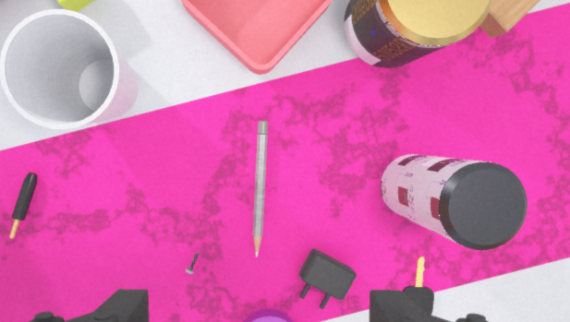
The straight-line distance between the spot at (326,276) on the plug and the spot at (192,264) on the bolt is 113 millimeters.
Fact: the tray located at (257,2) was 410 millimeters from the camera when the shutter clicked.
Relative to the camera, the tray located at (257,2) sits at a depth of 410 millimeters.
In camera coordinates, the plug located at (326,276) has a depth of 405 millimeters.
